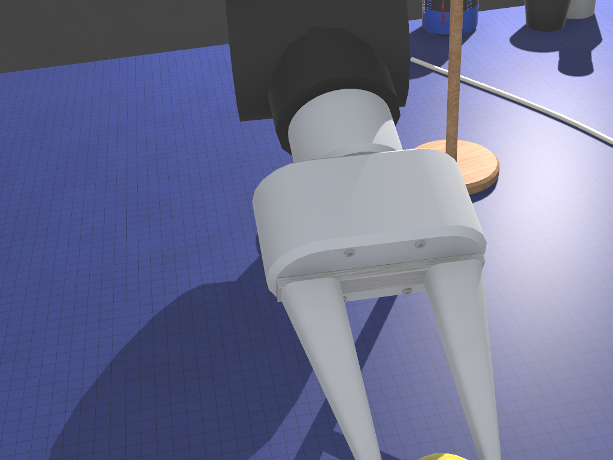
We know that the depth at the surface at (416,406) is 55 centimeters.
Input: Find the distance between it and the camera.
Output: 55 centimeters.
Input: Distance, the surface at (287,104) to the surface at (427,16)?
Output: Roughly 72.2 centimeters.
